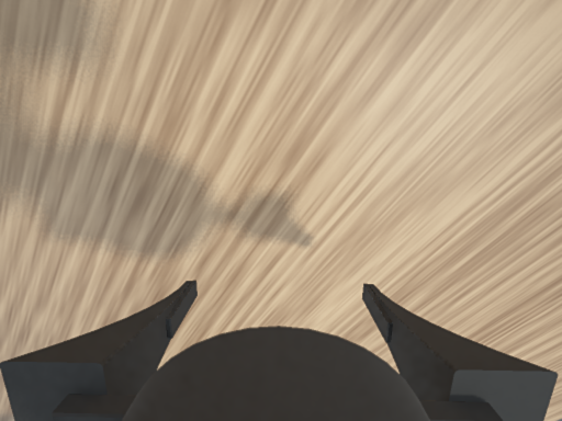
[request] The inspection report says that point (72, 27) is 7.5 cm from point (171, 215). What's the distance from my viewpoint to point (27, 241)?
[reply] 12.7 cm
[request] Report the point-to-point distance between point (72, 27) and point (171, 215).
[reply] 7.5 cm
